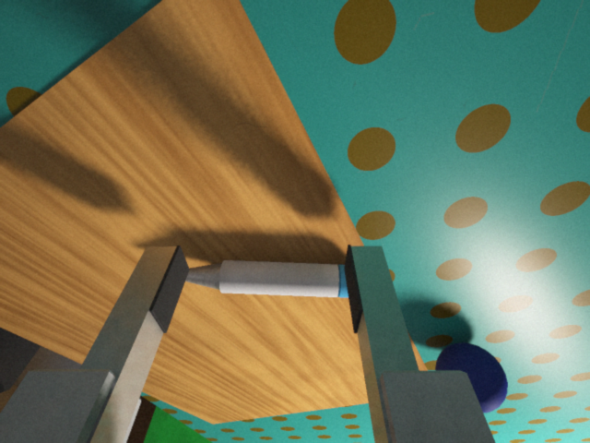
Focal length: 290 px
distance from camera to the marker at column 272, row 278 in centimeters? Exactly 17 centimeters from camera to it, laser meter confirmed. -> 17 cm
